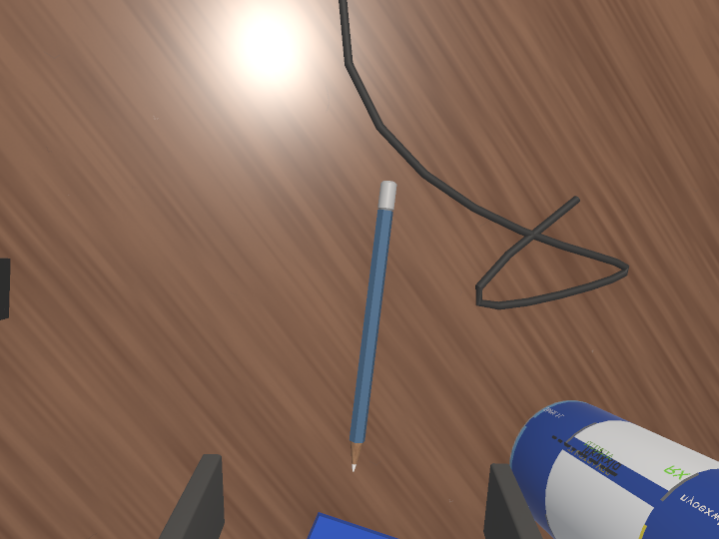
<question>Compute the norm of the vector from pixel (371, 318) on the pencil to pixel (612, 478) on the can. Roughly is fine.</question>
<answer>12 centimeters.</answer>
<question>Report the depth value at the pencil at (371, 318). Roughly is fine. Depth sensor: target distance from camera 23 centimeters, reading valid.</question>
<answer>23 centimeters.</answer>
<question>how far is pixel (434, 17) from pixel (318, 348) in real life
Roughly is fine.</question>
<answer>17 centimeters.</answer>
